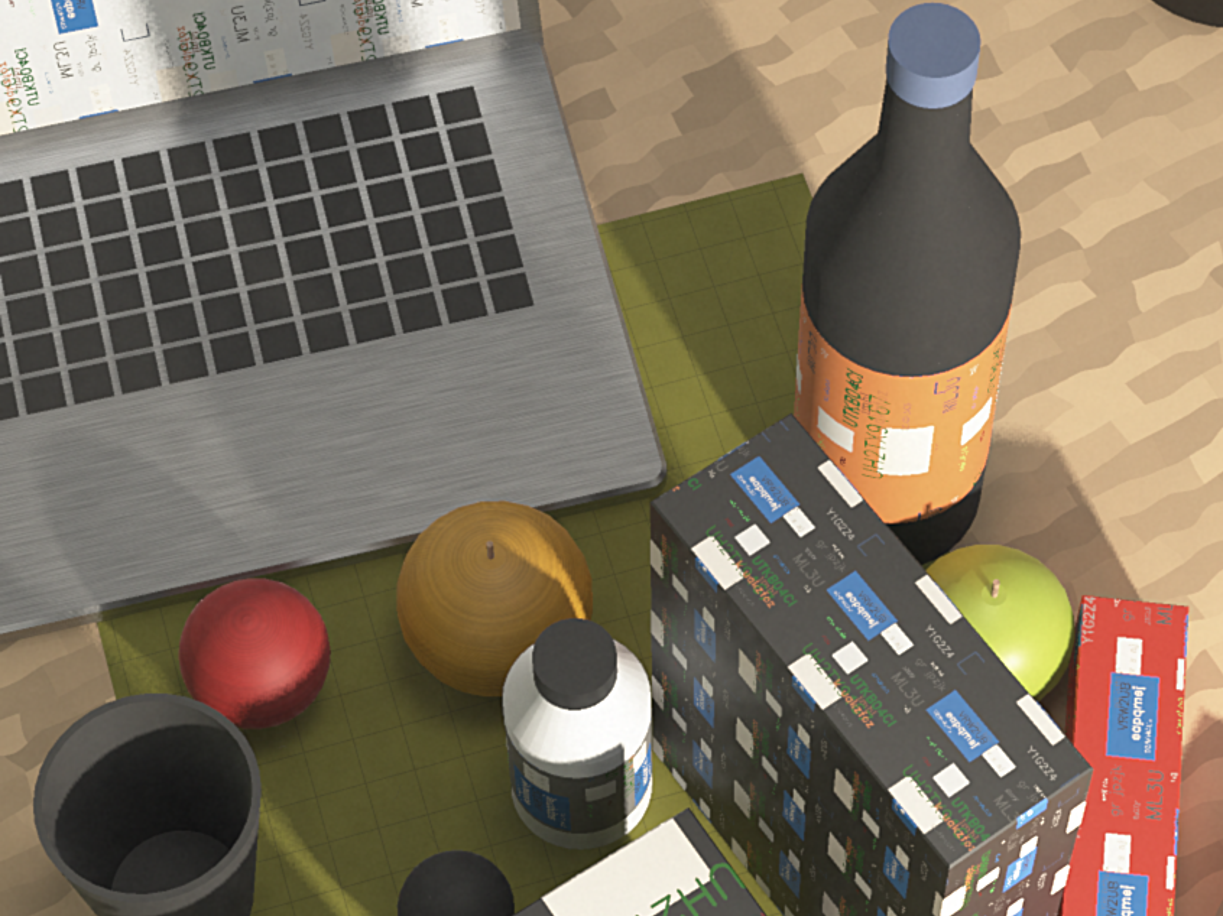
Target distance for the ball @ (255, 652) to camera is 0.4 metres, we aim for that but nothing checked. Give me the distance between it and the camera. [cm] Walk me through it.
Physical span ≈ 5.5 cm
Opposite edges: (192, 612), (318, 690)
Apparent span = √((318 - 192)² + (690 - 612)²) = 148 px
Focal length ≈ 3530 px
Depth = focal length × physical span / apparent span = 3530 × 5.5 / 148 = 131.2 cm
